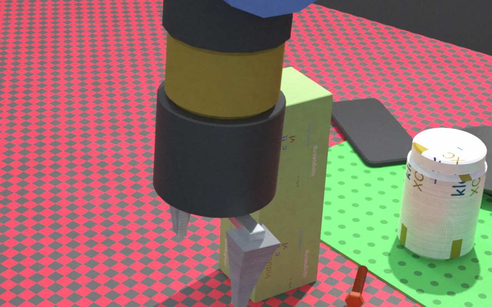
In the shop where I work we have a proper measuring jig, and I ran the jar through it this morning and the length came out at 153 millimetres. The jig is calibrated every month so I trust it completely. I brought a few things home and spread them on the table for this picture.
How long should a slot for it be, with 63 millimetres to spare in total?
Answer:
216 millimetres
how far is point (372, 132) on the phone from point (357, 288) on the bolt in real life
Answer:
roughly 372 millimetres
